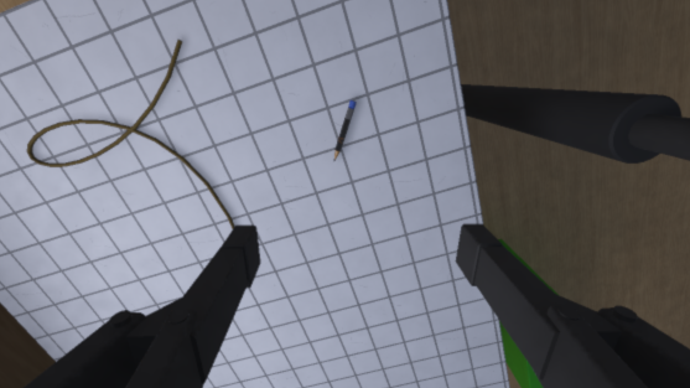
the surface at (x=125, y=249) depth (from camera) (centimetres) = 44.8
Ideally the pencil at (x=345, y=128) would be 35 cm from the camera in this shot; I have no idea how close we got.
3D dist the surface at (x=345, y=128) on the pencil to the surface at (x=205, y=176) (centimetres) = 21.1
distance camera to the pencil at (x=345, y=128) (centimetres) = 37.9
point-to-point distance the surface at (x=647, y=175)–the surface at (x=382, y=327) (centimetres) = 166.9
